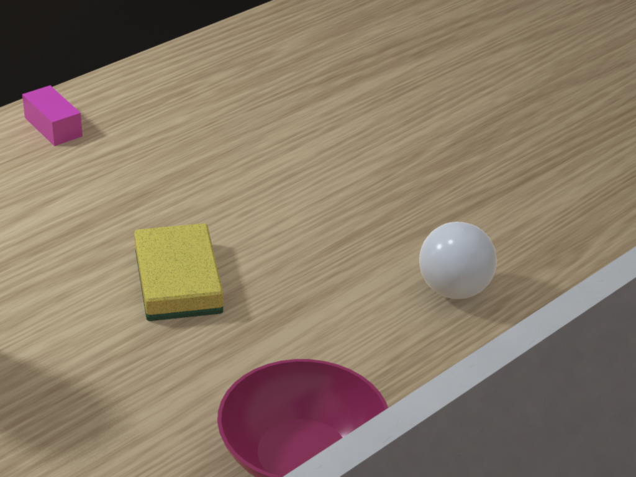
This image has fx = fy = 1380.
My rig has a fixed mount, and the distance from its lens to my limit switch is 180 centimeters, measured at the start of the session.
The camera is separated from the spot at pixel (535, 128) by 142.2 centimeters.
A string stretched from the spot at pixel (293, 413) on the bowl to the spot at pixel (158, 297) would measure 16.4 centimeters.
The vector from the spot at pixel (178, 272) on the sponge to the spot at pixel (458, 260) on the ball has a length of 23.8 centimeters.
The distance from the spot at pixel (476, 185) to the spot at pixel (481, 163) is 4 centimeters.
